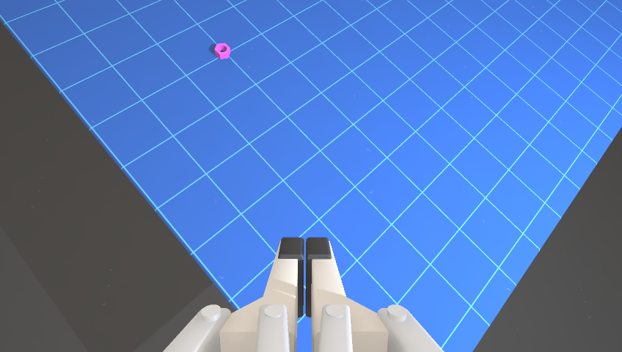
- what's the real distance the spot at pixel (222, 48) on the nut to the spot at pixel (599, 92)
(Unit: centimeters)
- about 55cm
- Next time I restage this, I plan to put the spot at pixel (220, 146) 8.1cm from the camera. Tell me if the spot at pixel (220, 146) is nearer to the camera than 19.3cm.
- no
